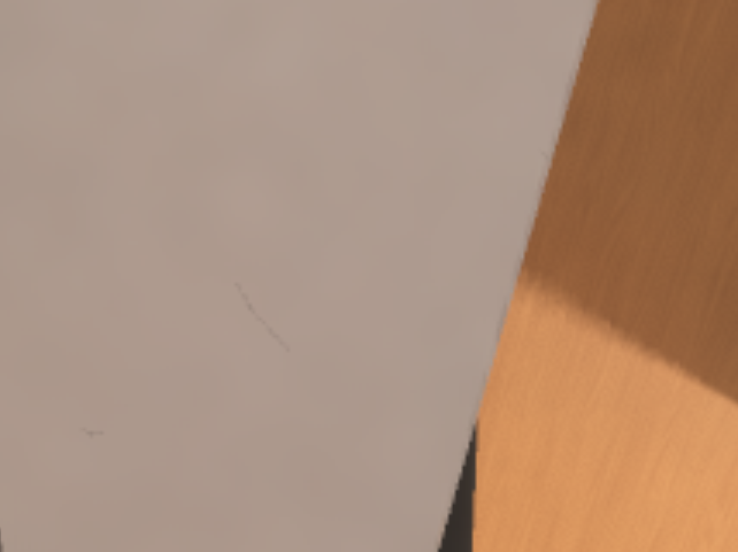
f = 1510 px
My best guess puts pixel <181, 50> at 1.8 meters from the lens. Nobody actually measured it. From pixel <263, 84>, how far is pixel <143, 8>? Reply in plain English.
That's roughly 0.039 meters.

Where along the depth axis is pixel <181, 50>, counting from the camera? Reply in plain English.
About 0.42 meters from the camera.

